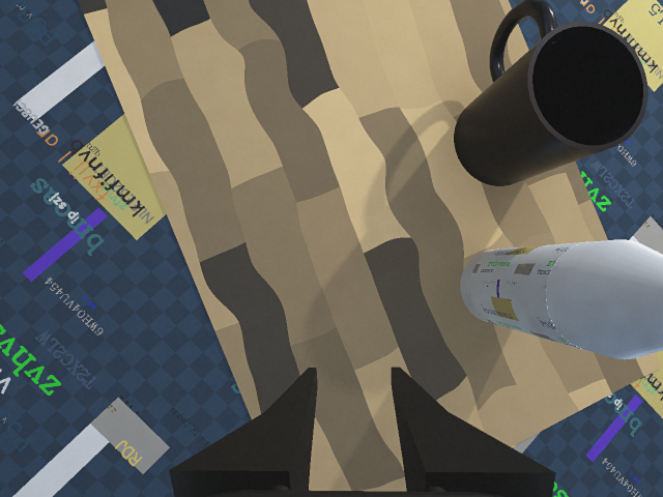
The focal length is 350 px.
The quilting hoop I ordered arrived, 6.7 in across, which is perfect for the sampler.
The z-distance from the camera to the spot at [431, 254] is 11 in.
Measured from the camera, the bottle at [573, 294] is 7 in away.
